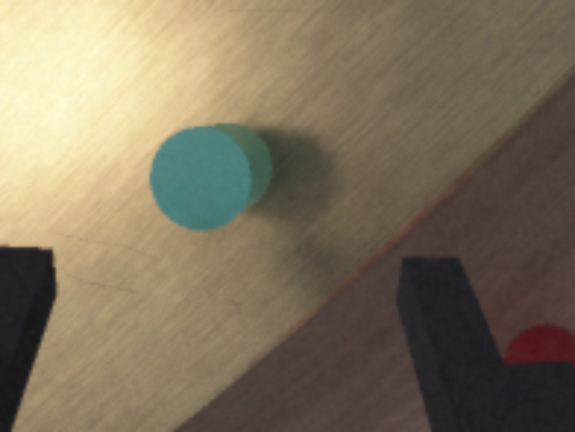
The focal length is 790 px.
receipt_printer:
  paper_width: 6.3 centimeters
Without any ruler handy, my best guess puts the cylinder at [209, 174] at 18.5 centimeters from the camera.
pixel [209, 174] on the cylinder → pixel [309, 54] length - 5.1 centimeters
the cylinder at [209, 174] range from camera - 18.7 centimeters
